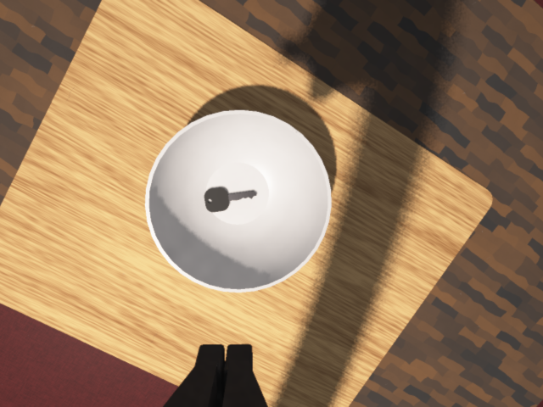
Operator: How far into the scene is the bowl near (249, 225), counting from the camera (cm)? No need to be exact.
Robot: 39
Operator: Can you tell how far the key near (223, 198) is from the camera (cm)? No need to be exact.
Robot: 37
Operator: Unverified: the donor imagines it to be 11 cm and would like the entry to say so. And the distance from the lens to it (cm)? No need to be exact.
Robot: 37
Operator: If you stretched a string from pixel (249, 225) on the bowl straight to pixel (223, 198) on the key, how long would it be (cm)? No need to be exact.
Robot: 4
